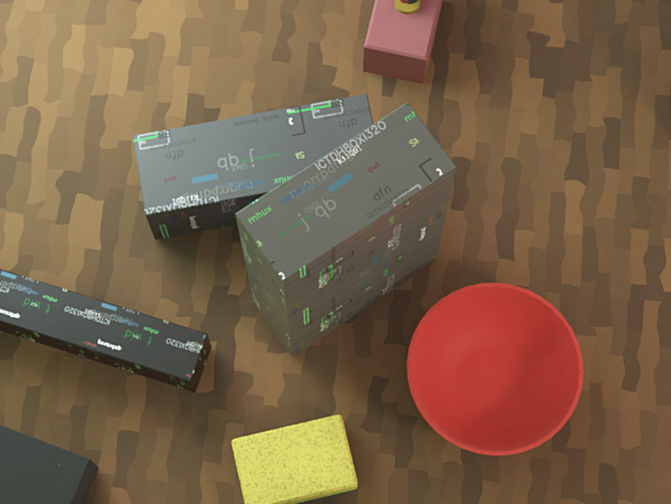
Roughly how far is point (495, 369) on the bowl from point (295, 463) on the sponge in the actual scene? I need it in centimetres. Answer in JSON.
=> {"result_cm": 18}
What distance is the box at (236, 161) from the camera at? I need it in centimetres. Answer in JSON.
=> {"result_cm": 120.6}
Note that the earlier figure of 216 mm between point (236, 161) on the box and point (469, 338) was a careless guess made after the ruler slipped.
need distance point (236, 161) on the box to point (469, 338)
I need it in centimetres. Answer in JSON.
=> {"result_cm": 23.6}
